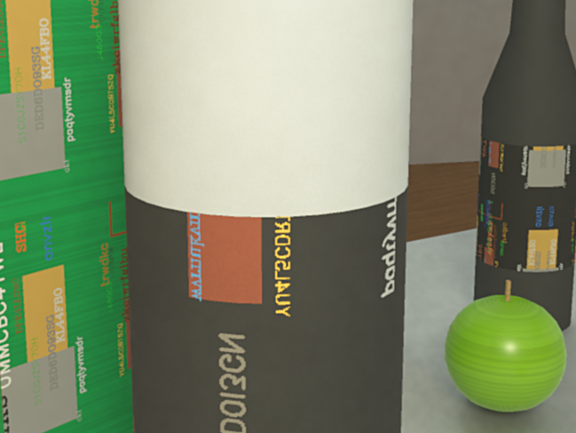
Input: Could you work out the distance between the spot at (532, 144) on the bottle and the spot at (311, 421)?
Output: 12.7 inches
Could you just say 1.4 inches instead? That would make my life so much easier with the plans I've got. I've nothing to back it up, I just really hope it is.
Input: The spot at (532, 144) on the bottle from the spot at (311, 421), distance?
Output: 12.7 inches
